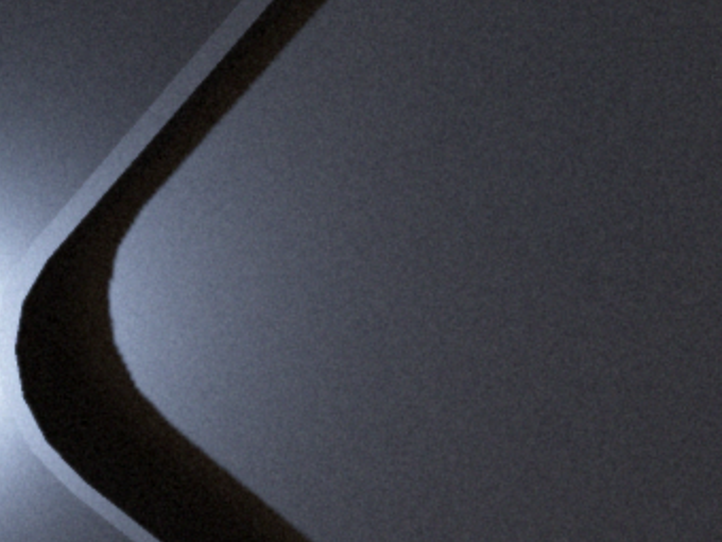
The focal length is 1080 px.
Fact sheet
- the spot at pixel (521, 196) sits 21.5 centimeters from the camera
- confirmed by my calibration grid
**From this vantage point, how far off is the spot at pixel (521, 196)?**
21.5 centimeters

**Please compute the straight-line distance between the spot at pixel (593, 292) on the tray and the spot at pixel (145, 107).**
9.6 centimeters

